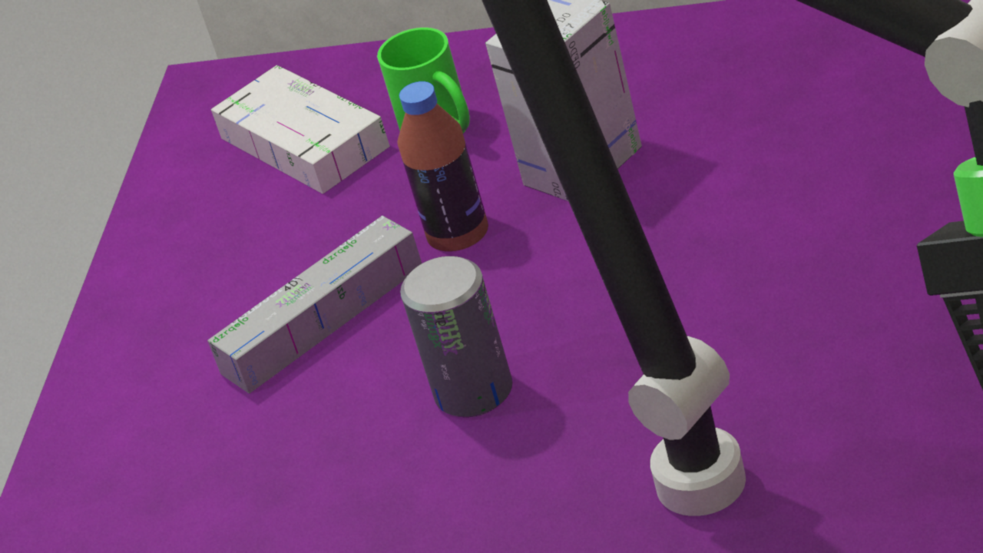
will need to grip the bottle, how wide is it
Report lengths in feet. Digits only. 0.2
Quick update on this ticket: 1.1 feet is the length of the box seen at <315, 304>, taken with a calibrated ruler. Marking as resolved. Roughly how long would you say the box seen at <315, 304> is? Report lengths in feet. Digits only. 1.1
